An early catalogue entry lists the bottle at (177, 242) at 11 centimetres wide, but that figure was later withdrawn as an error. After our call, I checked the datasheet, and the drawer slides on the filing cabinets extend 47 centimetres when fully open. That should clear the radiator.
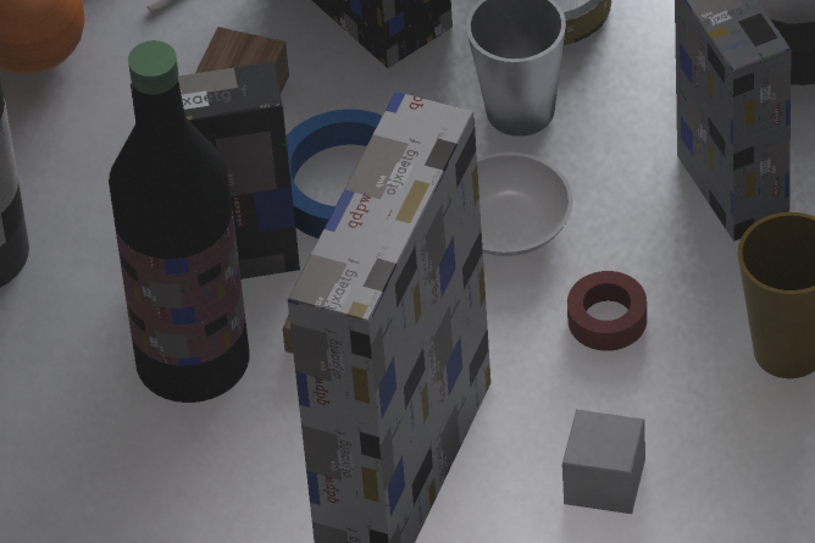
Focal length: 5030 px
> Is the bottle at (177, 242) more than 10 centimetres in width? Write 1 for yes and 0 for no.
0
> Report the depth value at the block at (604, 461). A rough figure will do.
around 324 centimetres
